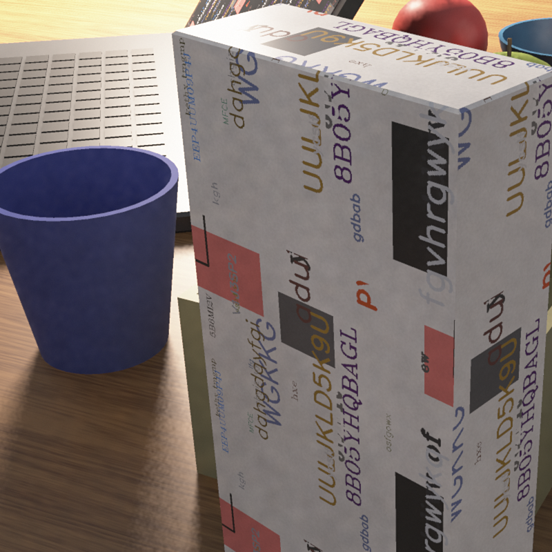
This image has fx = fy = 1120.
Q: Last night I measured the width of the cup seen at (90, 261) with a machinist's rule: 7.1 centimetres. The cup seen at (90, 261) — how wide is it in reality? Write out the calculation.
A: Physical span ~ 7.1 cm (as stated)
There's nothing to calculate: the width is 7.1 cm.
